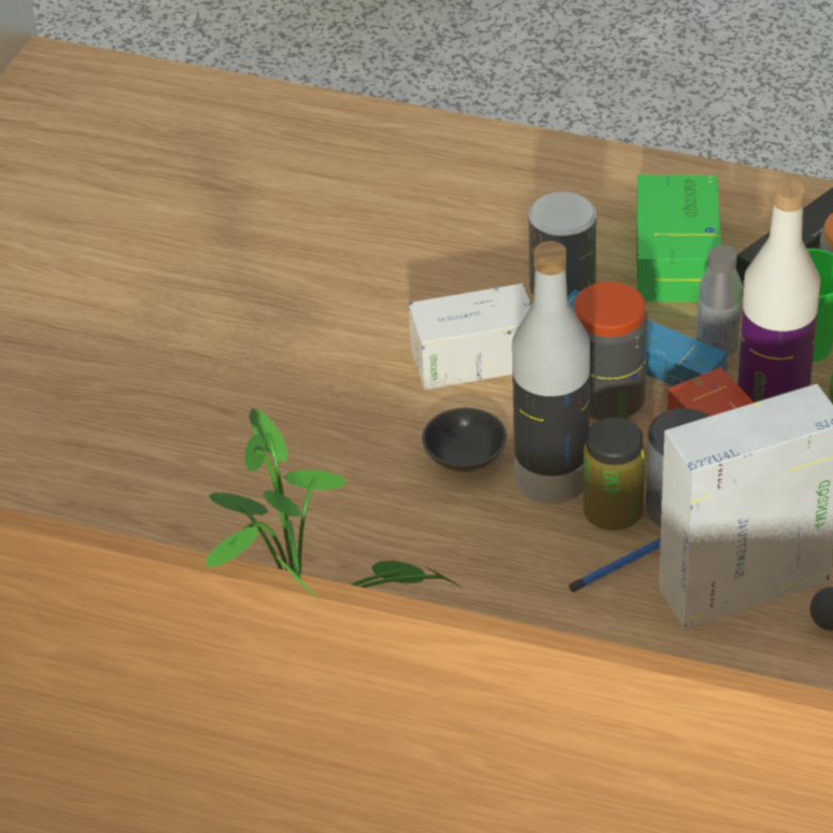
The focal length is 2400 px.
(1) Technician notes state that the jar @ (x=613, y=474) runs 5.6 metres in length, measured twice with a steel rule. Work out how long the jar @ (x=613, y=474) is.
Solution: About 0.12 metres, going by the photo. Is 5.6 metres a typo?
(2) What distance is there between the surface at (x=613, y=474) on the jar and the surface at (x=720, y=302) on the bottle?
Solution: Approx. 0.27 metres.
